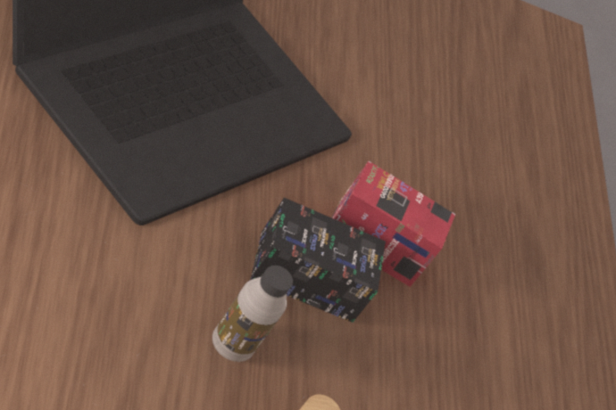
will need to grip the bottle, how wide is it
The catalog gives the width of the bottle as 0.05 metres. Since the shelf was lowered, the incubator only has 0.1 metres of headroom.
0.05 metres.
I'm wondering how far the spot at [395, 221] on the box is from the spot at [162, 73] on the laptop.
0.35 metres.
